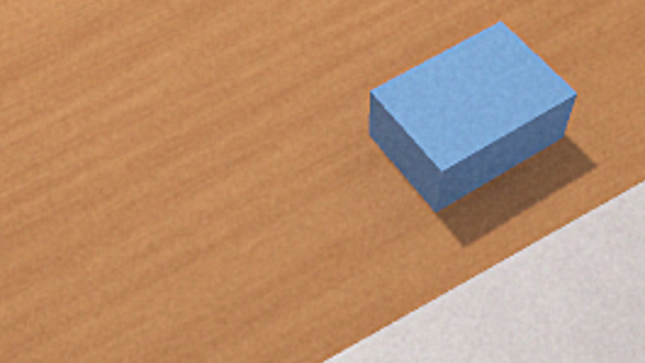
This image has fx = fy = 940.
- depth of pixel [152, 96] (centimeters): 50.7
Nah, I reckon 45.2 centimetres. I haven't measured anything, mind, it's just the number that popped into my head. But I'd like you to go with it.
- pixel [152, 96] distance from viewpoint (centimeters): 50.7
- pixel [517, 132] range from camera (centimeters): 44.9
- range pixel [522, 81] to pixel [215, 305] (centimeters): 18.3
